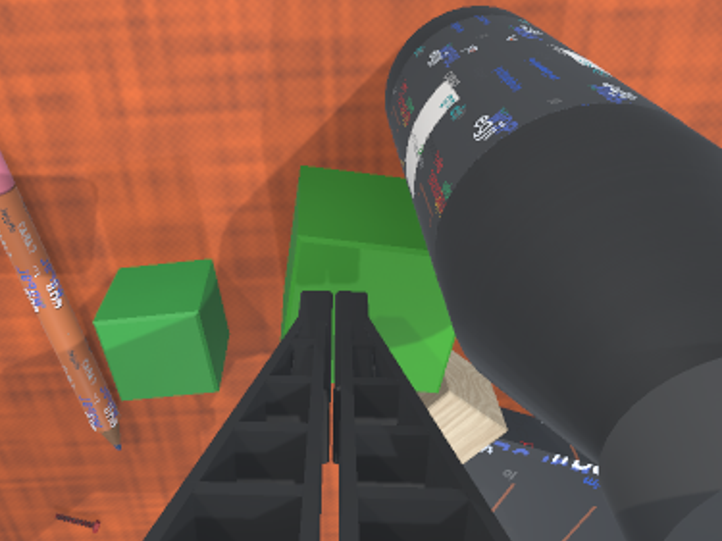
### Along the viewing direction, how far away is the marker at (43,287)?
~20.9 cm

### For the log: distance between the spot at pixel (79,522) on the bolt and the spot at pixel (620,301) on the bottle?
~28.2 cm

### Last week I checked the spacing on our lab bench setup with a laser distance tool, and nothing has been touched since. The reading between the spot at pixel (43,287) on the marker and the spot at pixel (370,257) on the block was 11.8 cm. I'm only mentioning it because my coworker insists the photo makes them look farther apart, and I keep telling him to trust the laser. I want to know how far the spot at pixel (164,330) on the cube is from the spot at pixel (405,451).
~10.8 cm

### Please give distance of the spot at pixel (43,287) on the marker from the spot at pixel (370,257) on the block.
11.8 cm

